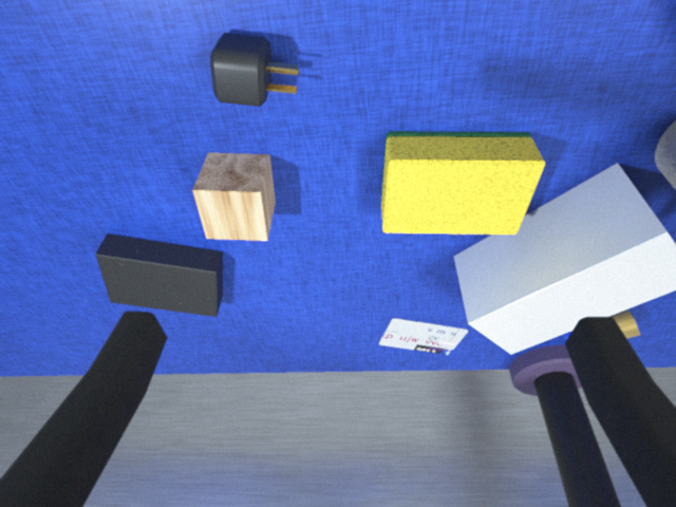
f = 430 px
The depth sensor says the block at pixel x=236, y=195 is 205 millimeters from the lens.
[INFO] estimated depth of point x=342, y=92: 200 millimeters.
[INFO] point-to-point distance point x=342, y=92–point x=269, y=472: 437 millimeters.
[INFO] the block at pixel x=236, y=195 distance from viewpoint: 205 millimeters.
